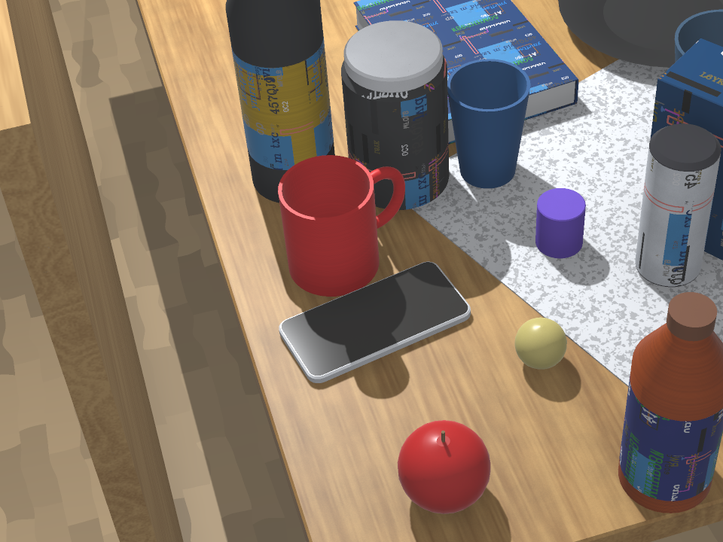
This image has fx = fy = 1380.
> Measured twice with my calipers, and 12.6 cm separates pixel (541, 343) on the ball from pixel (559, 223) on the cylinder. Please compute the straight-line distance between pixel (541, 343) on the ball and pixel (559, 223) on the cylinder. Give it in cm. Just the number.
12.6
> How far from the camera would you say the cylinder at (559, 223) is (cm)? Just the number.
114
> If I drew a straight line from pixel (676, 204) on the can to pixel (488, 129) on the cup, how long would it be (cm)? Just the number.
18.6
